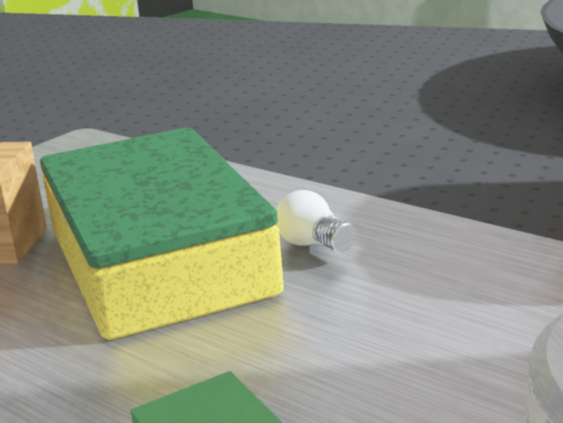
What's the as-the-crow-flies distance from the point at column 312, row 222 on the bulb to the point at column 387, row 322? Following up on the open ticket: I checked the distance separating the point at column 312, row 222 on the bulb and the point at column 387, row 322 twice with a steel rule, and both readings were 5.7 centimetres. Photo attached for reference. 5.7 centimetres.
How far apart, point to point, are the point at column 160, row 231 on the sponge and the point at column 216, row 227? About 1.9 centimetres.
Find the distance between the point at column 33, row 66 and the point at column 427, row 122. About 30.2 centimetres.
